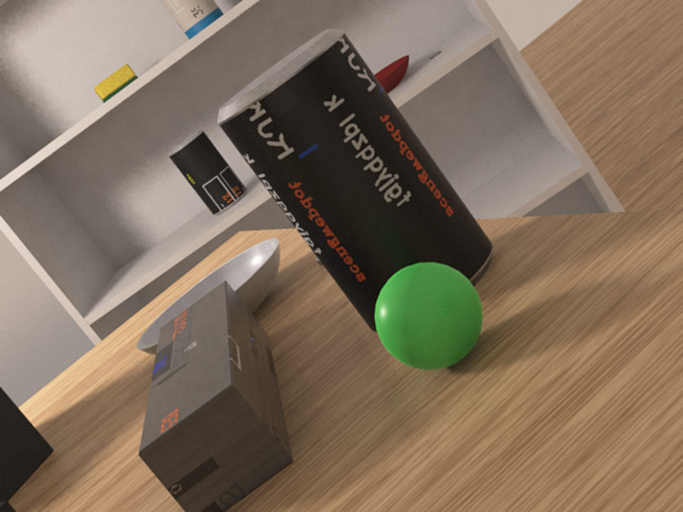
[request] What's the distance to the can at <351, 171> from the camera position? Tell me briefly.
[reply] Estimated at 46.7 cm.
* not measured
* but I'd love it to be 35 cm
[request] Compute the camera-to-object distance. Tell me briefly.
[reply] Somewhere near 46.7 cm.
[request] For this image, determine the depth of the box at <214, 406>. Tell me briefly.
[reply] 43.9 cm or so.
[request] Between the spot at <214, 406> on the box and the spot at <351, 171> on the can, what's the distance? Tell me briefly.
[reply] Roughly 10.9 cm in a straight line.
